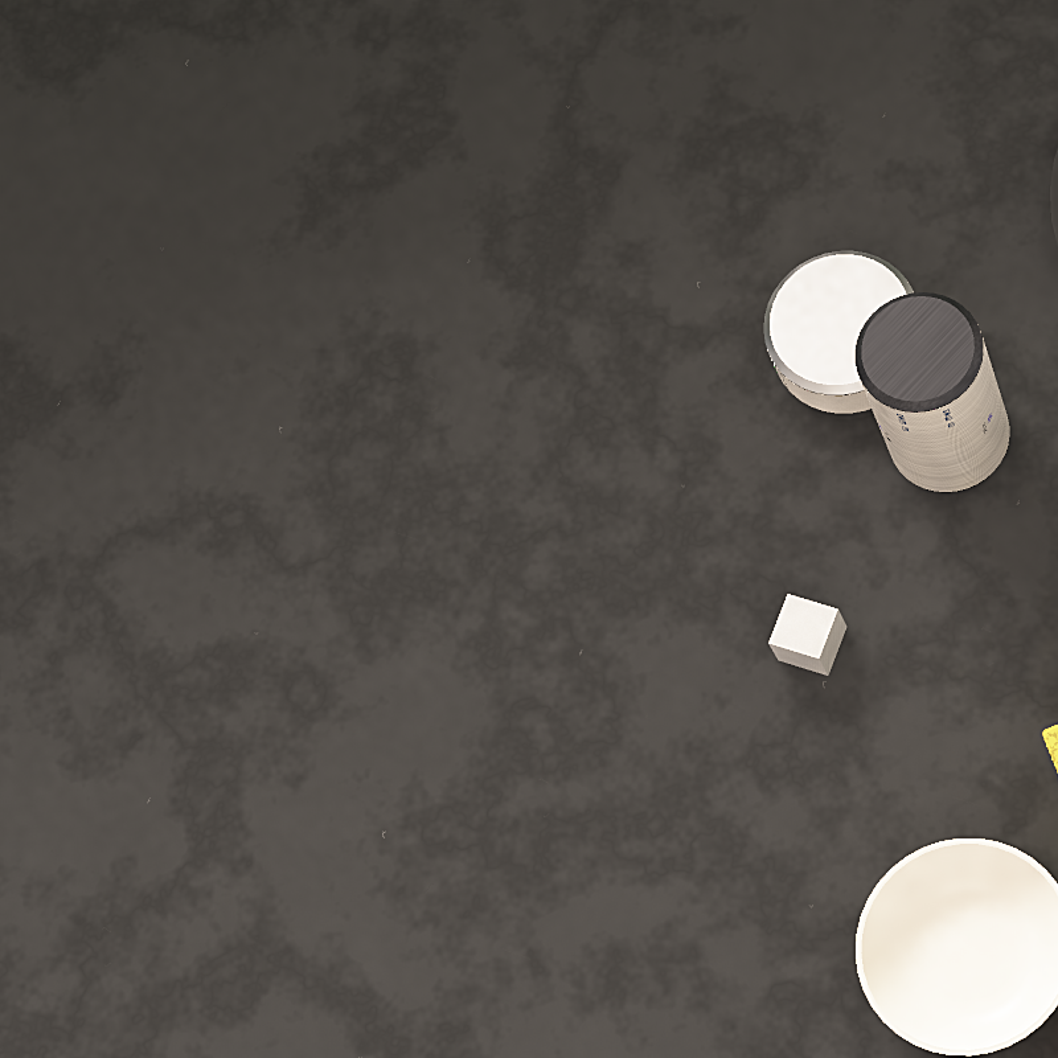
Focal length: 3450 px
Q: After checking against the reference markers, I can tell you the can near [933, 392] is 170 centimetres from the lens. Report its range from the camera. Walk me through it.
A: Depth ≈ 170.0 cm (from the question)
There's nothing to calculate: the depth is 170.0 cm.
